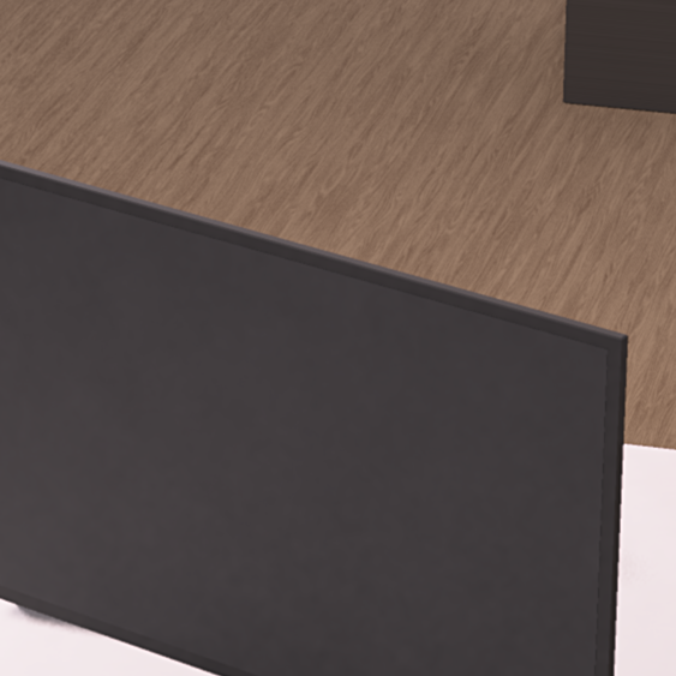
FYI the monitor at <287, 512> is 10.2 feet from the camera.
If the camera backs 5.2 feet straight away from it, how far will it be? That comes to 15.4 feet.
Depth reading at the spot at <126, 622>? The depth is 10.7 feet.
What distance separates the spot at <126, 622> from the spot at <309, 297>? 1.3 feet
